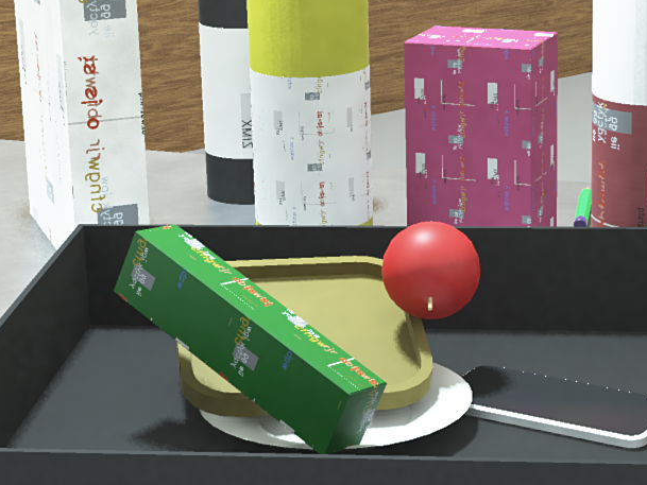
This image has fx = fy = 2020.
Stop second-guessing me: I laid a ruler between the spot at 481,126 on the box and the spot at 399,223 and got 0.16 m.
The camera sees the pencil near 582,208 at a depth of 1.66 m.
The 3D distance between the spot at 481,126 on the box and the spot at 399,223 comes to 0.16 m.
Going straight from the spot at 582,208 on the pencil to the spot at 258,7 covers 0.35 m.
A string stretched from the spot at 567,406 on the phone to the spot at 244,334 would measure 0.21 m.
